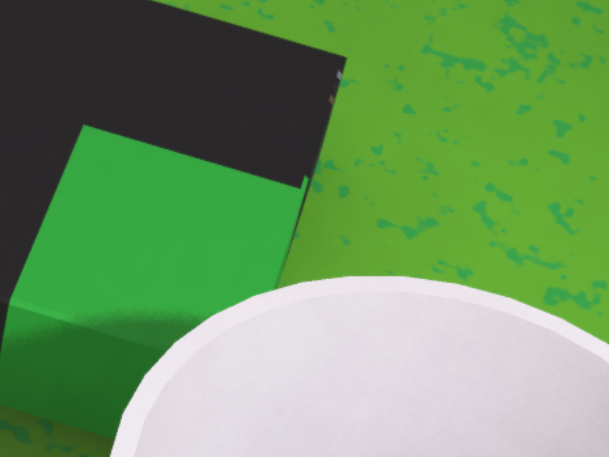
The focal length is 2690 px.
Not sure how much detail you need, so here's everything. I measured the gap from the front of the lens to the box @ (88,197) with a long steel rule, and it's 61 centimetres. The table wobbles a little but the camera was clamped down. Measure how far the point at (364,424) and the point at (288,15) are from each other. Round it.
~24 centimetres

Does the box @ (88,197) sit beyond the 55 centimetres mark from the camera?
Yes

